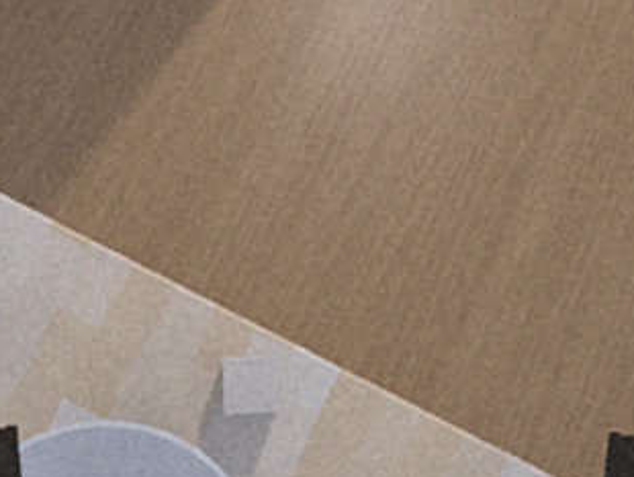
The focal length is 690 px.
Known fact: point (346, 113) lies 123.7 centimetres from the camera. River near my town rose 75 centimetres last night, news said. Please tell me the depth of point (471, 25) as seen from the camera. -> It's 127.4 centimetres away.
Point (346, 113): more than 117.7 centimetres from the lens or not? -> yes
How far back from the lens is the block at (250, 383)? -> That's 40.7 centimetres.
